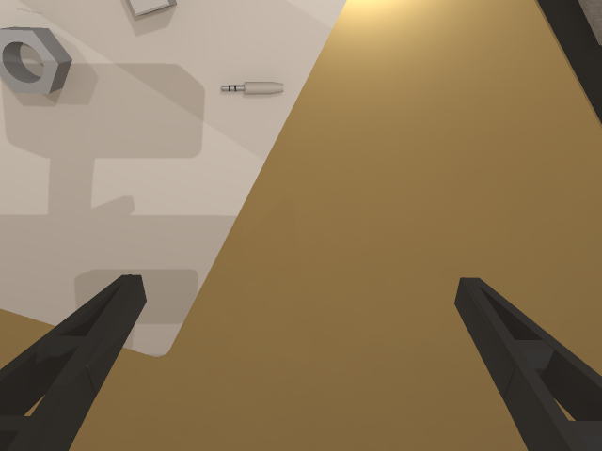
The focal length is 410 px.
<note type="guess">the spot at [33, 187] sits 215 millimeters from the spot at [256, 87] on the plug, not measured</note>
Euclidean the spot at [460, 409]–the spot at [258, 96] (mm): 355
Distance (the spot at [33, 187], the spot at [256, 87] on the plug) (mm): 166
